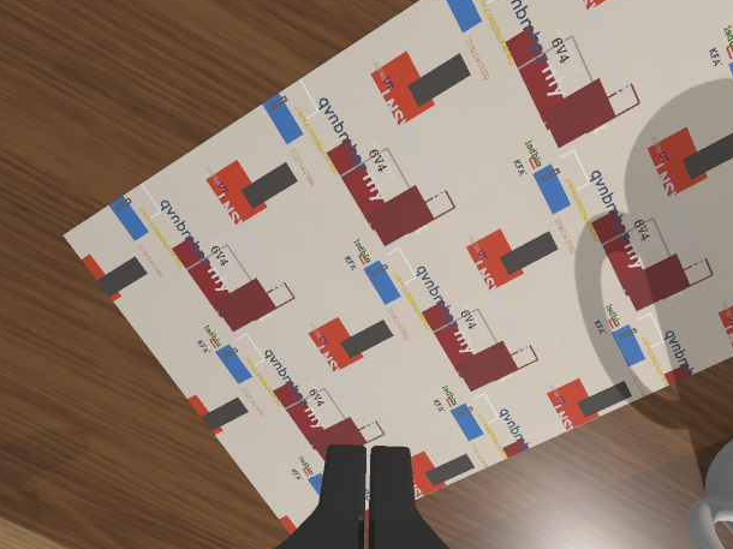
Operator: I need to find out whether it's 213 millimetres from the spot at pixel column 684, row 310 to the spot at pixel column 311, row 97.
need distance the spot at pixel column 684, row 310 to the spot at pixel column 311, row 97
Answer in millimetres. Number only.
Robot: 195
